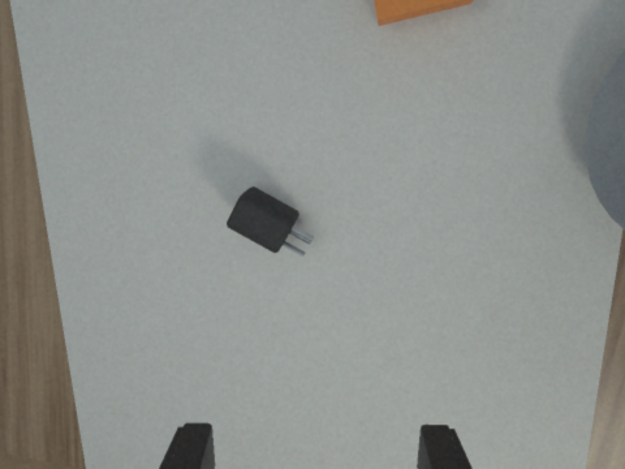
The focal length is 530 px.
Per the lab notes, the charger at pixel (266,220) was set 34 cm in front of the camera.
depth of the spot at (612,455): 39.3 cm.
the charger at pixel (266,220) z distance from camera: 34 cm.
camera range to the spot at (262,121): 35.7 cm.
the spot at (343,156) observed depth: 35.6 cm.
